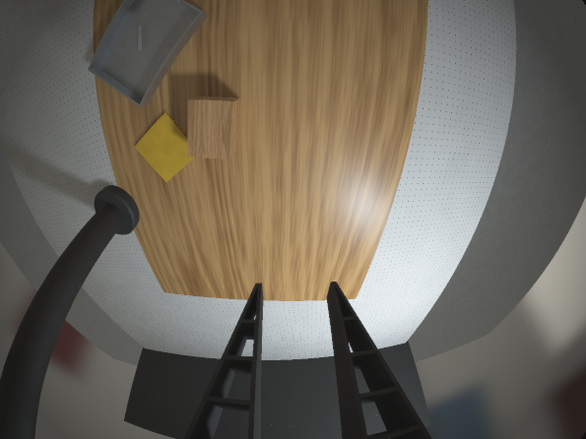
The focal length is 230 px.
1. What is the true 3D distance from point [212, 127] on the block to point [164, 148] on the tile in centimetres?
8.9 centimetres
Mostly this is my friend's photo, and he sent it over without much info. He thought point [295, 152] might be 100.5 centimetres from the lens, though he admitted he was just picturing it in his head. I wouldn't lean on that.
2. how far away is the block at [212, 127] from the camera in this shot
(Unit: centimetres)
22.1 centimetres
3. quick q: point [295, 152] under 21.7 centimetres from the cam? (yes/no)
no
